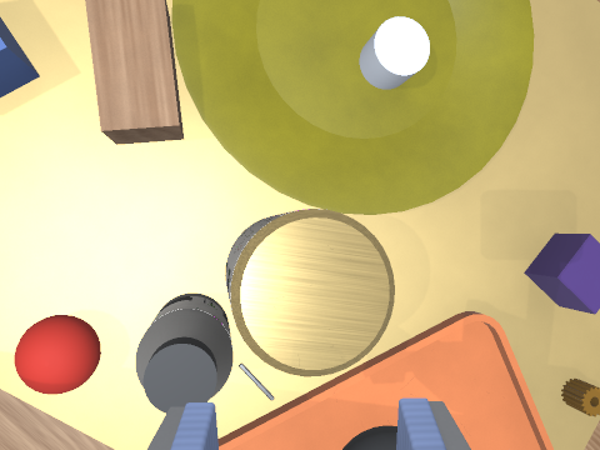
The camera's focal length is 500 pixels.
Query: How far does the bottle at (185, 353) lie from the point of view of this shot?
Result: ~0.212 m
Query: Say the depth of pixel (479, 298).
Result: ~0.348 m
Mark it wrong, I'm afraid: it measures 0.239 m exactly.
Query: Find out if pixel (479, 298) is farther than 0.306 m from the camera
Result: No
